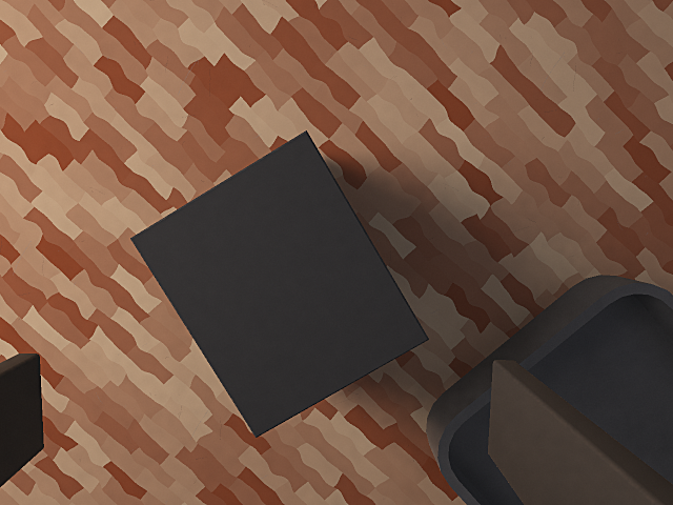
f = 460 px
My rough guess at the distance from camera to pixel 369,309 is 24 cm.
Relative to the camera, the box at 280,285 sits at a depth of 20.1 cm.
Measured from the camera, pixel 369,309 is 20.3 cm away.
